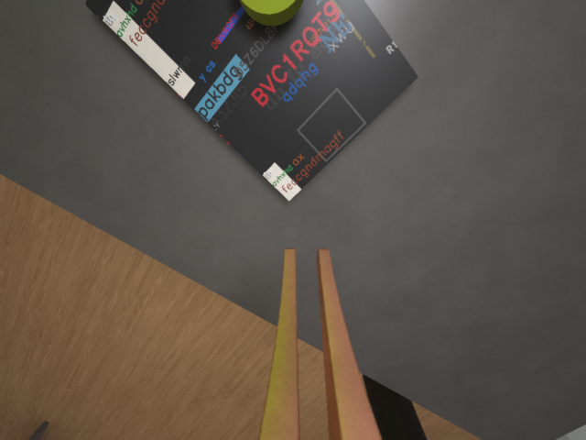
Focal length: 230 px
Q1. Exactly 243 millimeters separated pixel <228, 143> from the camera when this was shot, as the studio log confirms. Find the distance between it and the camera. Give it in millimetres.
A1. 243 millimeters

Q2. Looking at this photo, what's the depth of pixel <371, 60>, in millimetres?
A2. About 212 millimeters

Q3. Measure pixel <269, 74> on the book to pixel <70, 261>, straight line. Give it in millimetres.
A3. About 1680 millimeters

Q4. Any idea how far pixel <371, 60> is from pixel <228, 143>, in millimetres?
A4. About 155 millimeters

